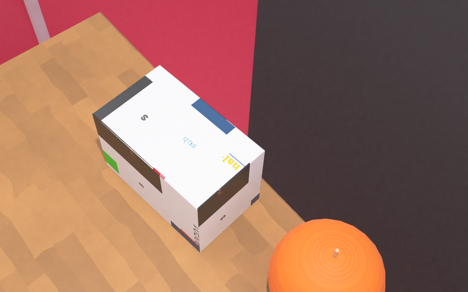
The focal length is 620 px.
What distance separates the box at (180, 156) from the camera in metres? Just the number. 0.45
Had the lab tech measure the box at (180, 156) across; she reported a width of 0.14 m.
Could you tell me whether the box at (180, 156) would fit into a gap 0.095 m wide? Nope.
